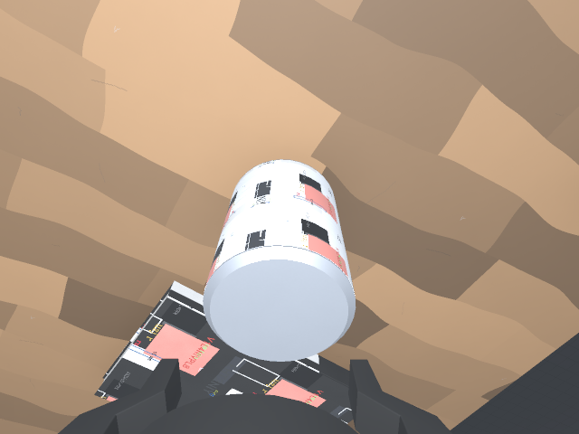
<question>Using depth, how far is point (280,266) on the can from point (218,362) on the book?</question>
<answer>About 20.6cm.</answer>
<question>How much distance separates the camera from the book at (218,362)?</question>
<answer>About 33.5cm.</answer>
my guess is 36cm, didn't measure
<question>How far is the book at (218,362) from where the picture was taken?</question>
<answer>About 33.5cm.</answer>
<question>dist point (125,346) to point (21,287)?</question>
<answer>About 10cm.</answer>
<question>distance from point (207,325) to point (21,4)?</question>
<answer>About 24.3cm.</answer>
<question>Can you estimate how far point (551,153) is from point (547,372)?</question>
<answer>About 143.4cm.</answer>
